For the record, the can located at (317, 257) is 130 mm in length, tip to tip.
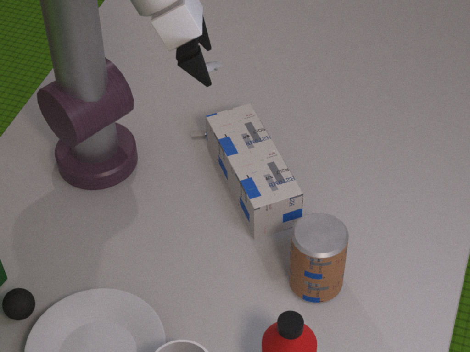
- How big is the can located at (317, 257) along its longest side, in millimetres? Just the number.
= 130
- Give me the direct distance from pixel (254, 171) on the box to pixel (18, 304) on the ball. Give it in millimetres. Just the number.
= 384
